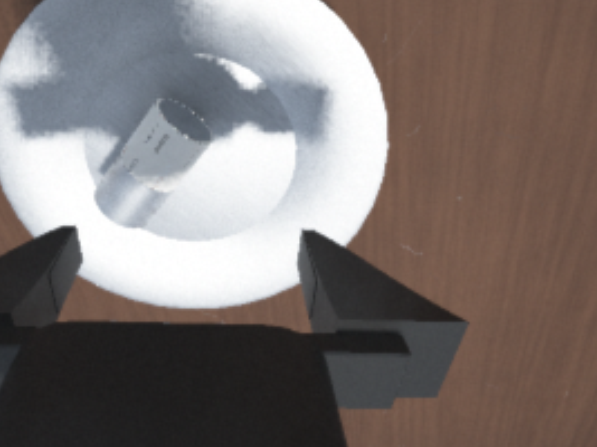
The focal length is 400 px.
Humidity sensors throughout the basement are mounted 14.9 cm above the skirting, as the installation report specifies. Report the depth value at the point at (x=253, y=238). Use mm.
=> 244mm
